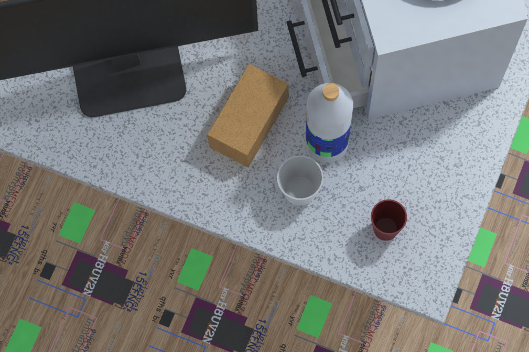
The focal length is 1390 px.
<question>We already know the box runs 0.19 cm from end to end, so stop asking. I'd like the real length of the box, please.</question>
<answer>That 0.19 cm doesn't fit this picture. I'd estimate 0.19 m.</answer>
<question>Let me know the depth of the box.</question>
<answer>About 2.77 m</answer>
